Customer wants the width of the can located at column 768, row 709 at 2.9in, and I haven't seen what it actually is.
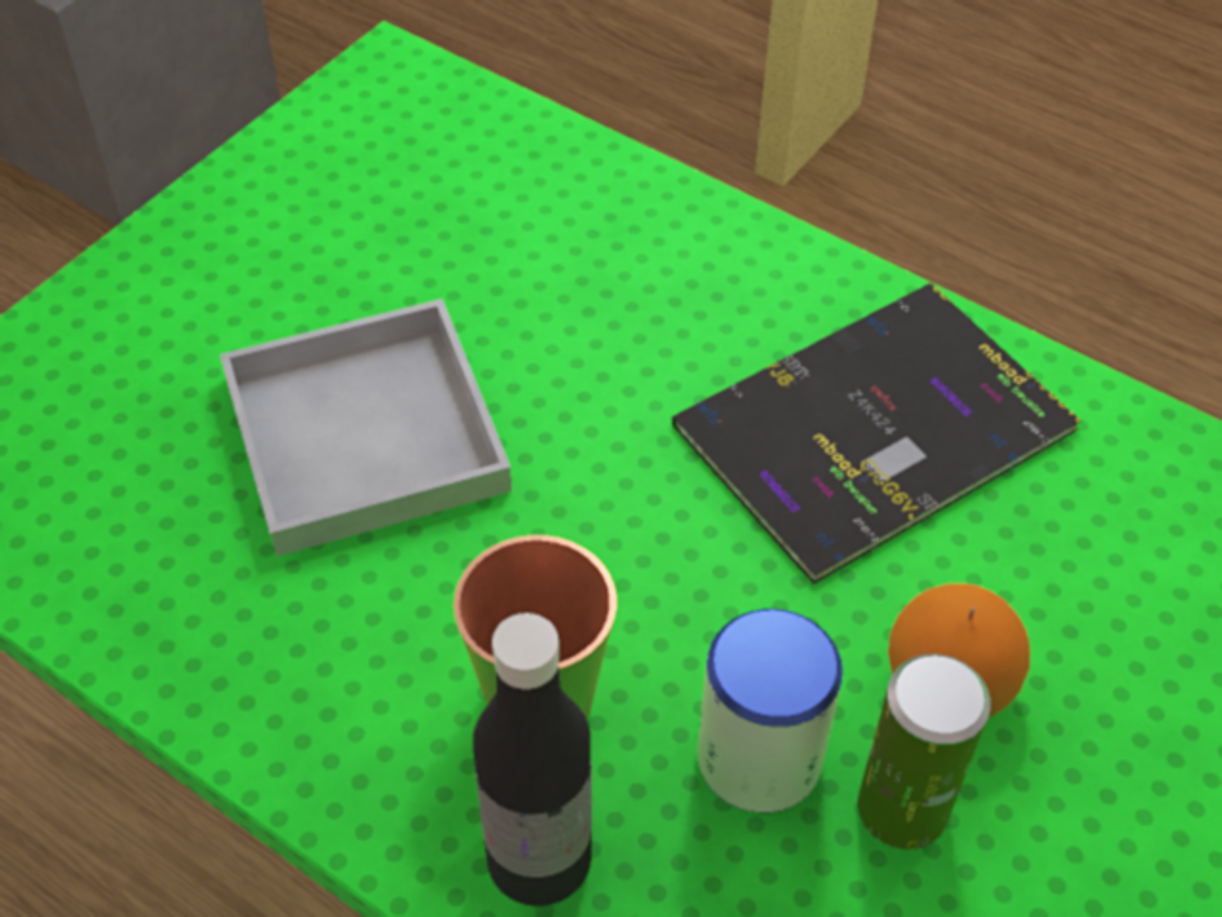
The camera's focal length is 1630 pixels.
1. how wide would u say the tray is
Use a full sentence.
The tray has a width of 6.3in.
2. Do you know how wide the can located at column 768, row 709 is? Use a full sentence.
Width-wise, the can located at column 768, row 709 comes in at 2.8in.
